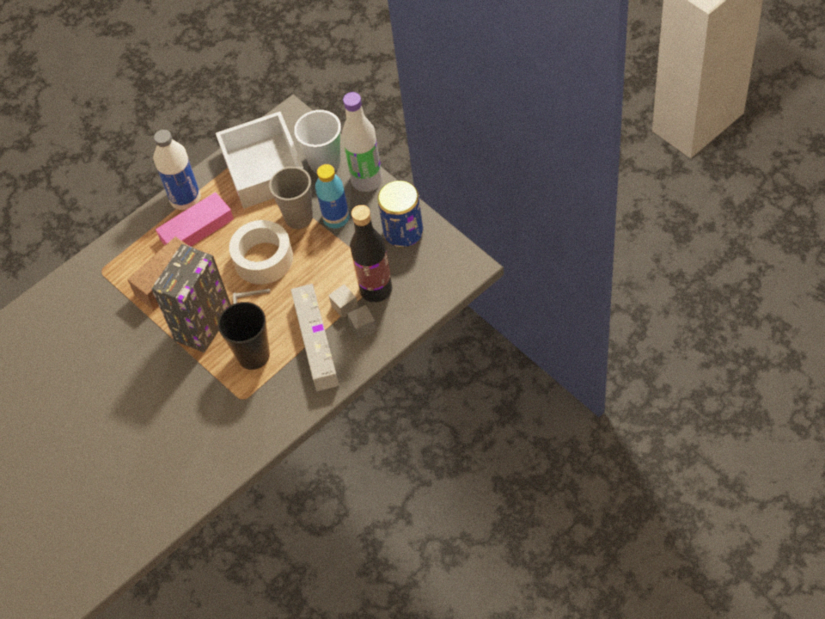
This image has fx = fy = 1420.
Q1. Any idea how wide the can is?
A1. 0.07 meters.

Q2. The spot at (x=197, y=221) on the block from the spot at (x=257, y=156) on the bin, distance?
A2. 0.2 meters.

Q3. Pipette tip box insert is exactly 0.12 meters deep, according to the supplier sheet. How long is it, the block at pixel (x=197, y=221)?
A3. 0.14 meters.

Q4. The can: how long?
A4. 0.12 meters.

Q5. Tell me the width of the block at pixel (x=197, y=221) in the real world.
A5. 0.06 meters.

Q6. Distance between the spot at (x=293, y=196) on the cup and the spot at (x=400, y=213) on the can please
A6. 0.24 meters.

